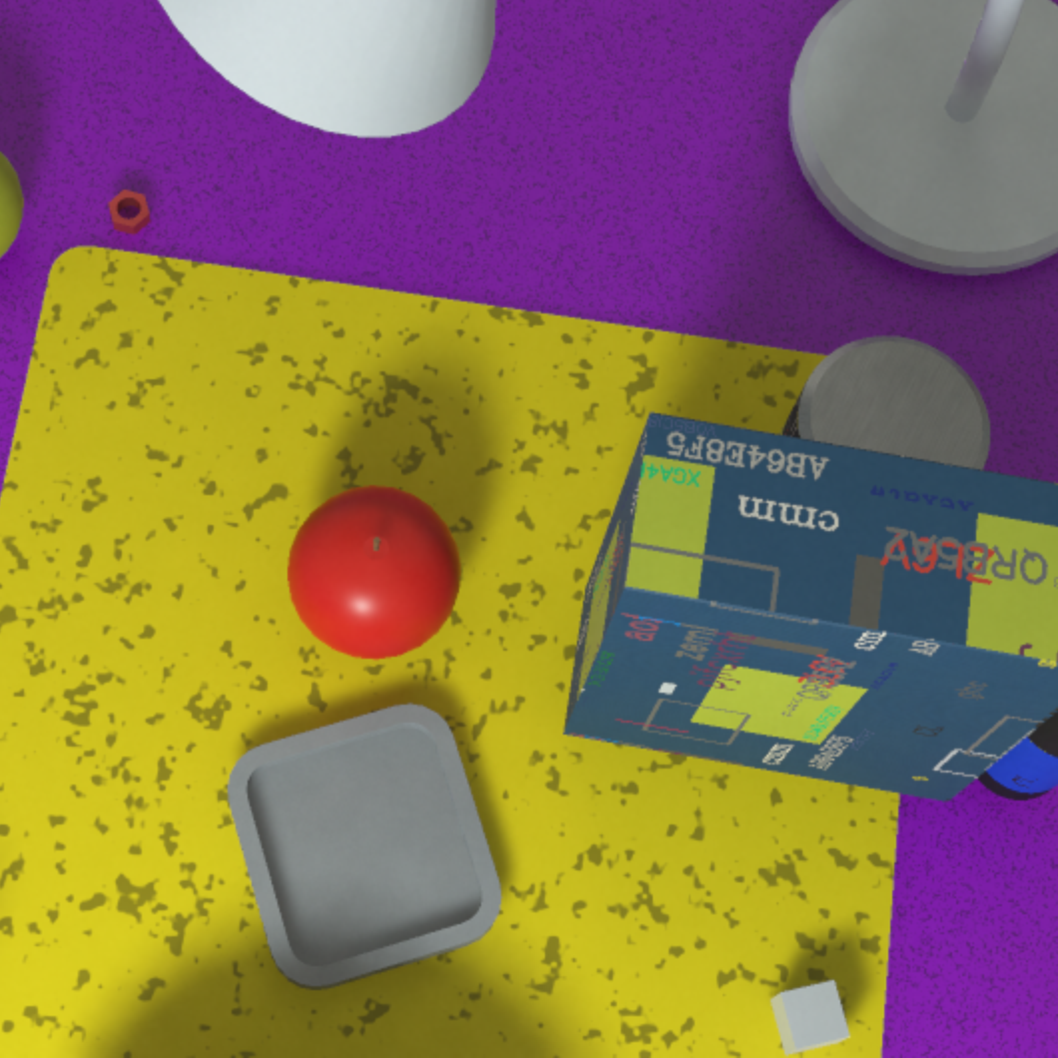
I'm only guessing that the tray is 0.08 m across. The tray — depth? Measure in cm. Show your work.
True span ≈ 9.2 cm
Edges: (249, 880), (475, 813)
Span in the image = √((475 - 249)² + (880 - 813)²) = 236 px
Focal length ≈ 2380 px
Distance = focal length · true span / span in the image = 2380 · 9.2 / 236 = 92.8 cm
